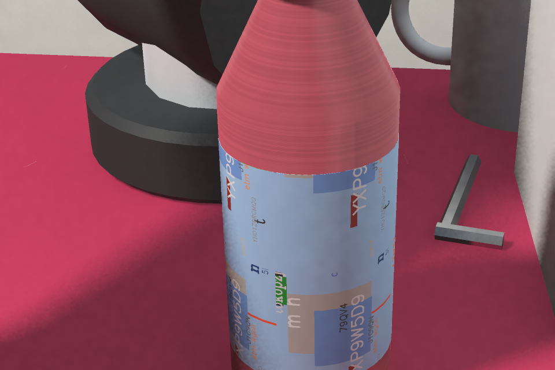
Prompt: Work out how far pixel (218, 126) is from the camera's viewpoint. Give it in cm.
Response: 30.9 cm

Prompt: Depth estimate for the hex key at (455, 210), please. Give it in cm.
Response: 44 cm

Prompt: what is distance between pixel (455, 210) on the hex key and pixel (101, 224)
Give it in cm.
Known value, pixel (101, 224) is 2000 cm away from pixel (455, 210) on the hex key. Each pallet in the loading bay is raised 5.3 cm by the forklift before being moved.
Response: I think there's been a mix-up: it looks like 15.5 cm, not 2000 cm.

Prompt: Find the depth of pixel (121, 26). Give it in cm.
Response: 48.7 cm

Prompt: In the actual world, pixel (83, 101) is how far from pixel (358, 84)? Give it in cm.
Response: 31 cm

